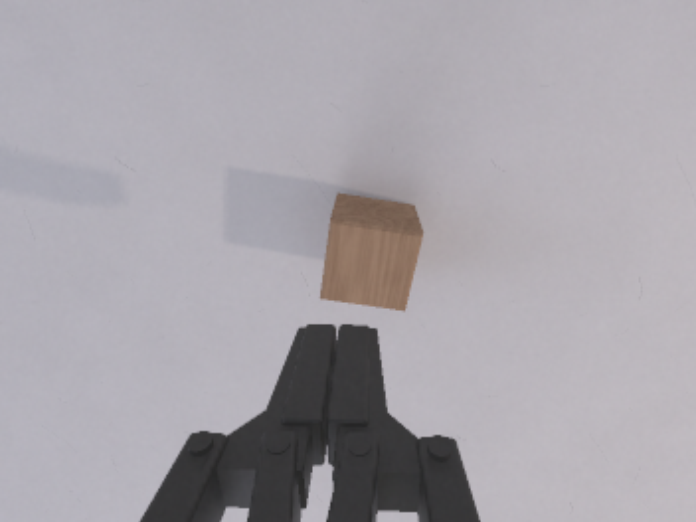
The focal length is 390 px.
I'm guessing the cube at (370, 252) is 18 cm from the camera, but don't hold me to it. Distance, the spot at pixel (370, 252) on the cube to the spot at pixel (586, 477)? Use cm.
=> Around 22.2 centimeters
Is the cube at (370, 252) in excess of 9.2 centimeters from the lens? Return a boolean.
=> True
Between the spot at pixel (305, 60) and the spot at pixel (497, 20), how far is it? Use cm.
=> Around 7.5 centimeters
